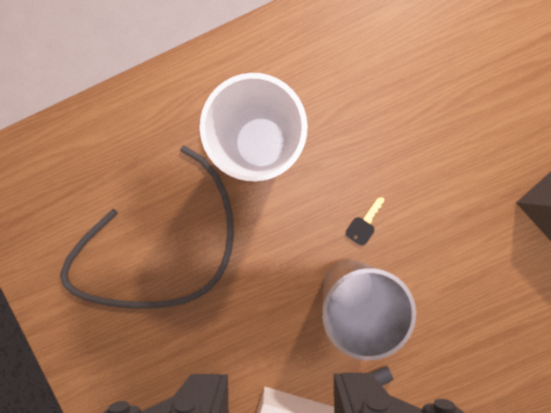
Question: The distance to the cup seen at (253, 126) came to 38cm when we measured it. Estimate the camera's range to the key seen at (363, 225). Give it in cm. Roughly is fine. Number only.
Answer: 39

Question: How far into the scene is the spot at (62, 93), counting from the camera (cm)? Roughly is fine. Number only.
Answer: 115

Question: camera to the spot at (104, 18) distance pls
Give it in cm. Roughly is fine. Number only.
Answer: 114

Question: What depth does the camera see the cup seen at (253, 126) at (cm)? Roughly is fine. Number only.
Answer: 38

